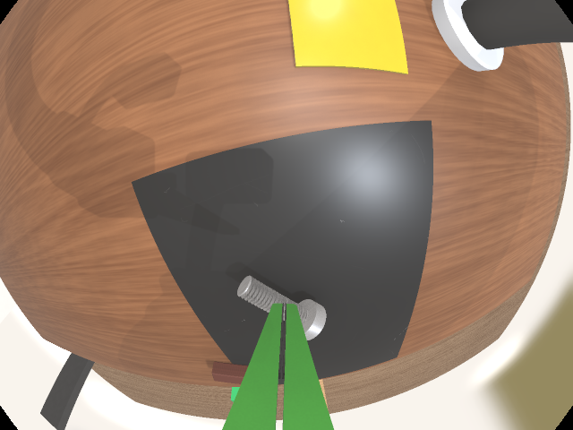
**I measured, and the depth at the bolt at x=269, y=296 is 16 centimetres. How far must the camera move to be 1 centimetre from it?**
15 centimetres

